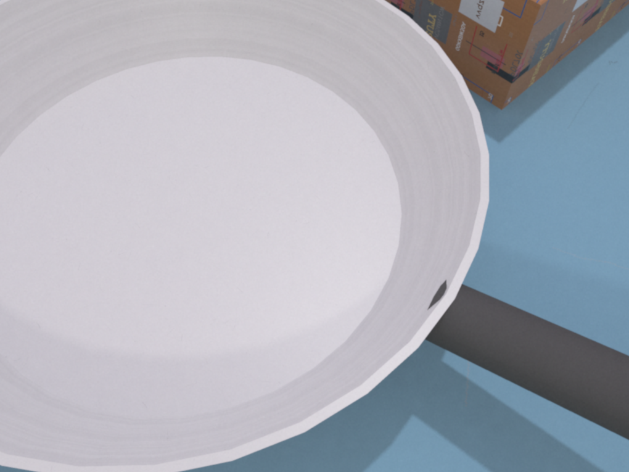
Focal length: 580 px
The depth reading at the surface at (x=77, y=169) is 263 millimeters.
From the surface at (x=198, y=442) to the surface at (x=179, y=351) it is 52 millimeters.
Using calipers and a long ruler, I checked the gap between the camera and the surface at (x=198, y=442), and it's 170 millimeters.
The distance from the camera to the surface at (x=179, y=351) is 217 millimeters.
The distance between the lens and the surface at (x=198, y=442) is 170 millimeters.
